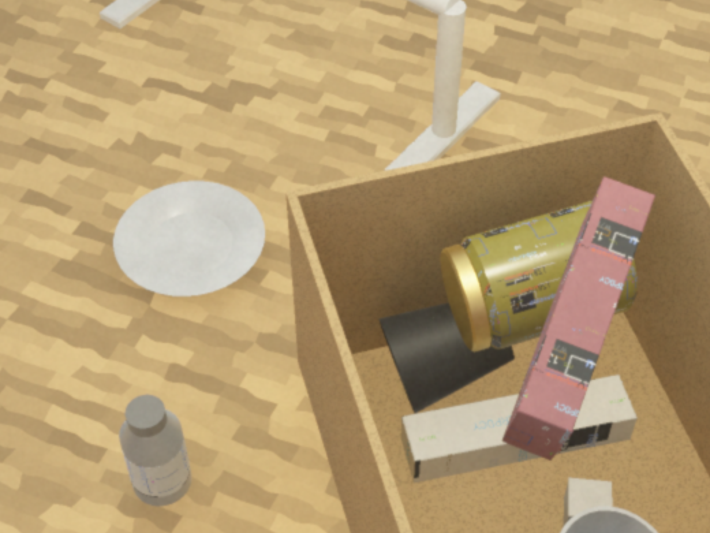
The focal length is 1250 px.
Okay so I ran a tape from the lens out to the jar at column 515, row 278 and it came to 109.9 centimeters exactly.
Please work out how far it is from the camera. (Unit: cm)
109.9
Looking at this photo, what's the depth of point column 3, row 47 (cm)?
164
